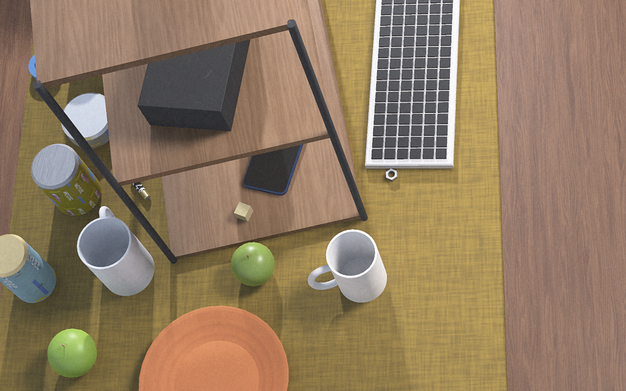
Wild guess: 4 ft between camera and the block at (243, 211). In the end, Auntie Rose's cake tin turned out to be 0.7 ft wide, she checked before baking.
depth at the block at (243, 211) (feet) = 6.4
